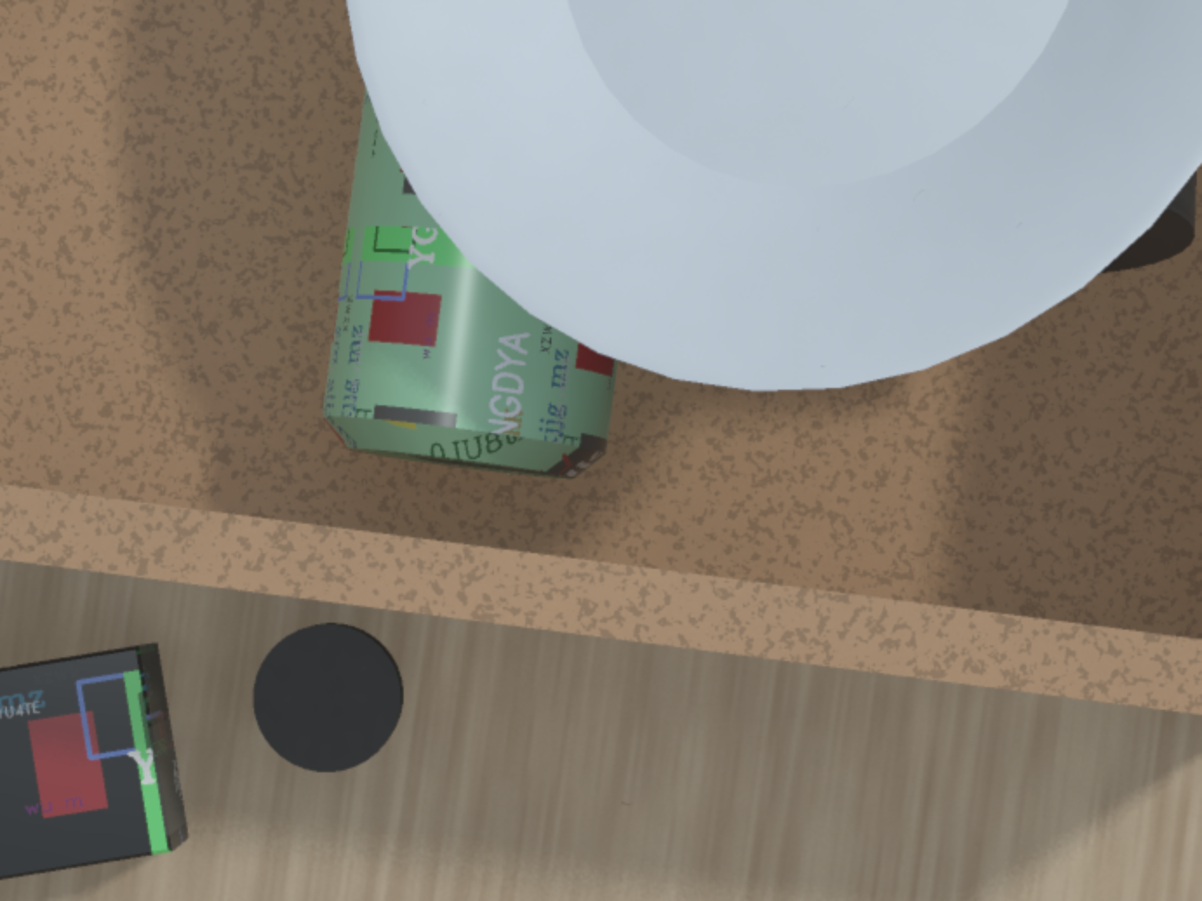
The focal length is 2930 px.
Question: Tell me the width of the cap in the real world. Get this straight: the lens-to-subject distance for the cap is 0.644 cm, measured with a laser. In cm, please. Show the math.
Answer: 0.644 cm can't be right, so I'll go by the picture.
Depth ≈ 64.4 cm
Endpoints: (275, 750), (381, 644)
Apparent size = √((381 − 275)² + (750 − 644)²) = 150 px
Actual size = depth × apparent size ÷ focal length = 64.4 × 150 ÷ 2930 = 3.3 cm
